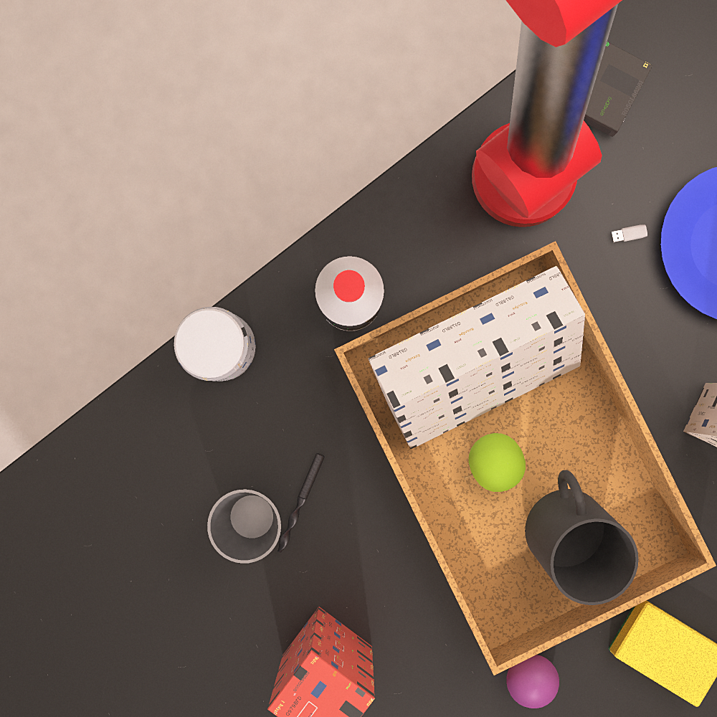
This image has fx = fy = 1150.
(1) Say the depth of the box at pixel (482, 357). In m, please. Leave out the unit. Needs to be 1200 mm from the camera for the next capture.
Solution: 1.122
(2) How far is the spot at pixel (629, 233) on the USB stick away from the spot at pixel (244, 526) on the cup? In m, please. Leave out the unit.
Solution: 0.539
